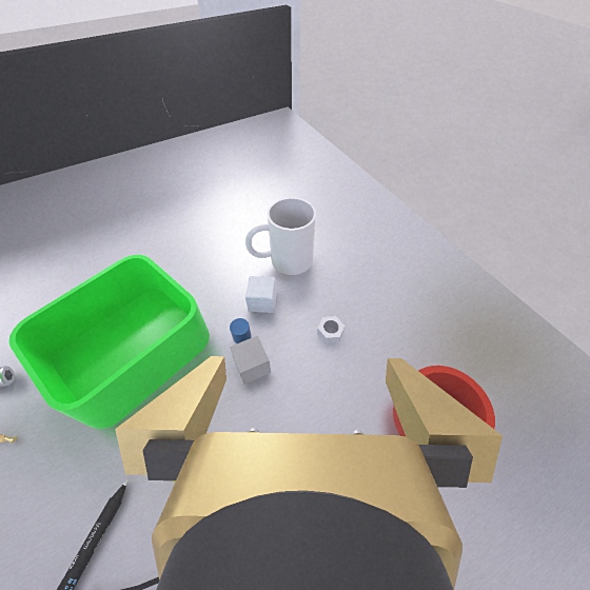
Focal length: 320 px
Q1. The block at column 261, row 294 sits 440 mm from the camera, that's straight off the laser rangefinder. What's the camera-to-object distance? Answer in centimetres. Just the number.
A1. 44

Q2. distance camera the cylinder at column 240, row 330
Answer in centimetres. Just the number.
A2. 42

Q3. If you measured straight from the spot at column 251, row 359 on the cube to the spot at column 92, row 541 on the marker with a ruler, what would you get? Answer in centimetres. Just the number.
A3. 22.3

